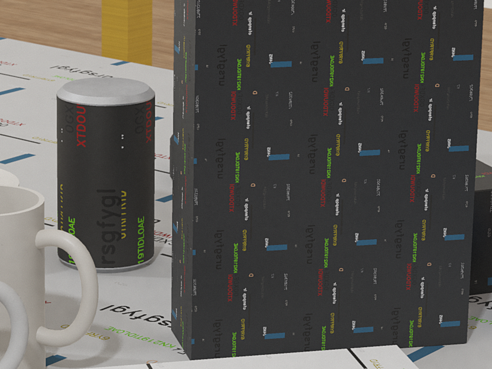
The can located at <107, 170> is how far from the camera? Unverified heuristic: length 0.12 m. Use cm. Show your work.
Real span ≈ 13.3 cm
Opposite edges: (105, 77), (105, 273)
Span in the image = 273 - 77 = 196 px
Focal length ≈ 2100 px
Distance = focal length · real span / span in the image = 2100 · 13.3 / 196 = 142.5 cm
